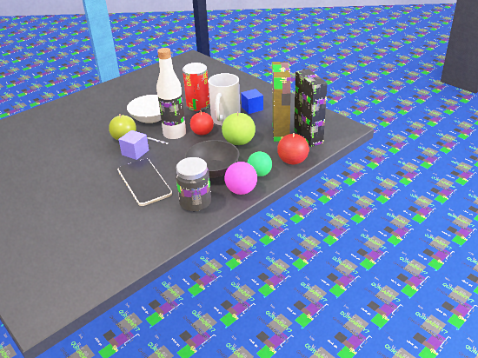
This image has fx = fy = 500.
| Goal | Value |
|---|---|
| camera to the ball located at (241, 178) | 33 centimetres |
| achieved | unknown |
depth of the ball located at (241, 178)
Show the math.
Actual span ~ 6.6 cm
Endpoints: (225, 178), (256, 178)
Span in the image = 256 - 225 = 31 px
Depth = focal length * actual span / span in the image = 500 * 6.6 / 31 = 106.5 cm
